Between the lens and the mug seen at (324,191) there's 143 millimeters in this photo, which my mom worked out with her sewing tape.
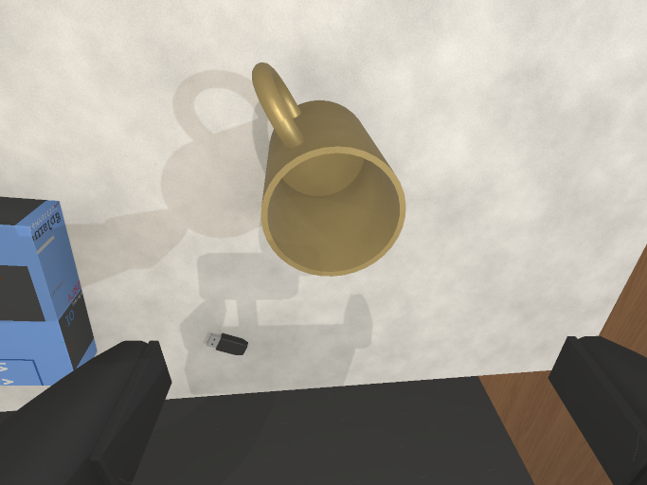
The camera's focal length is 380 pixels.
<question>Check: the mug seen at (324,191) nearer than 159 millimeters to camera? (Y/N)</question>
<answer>Y.</answer>
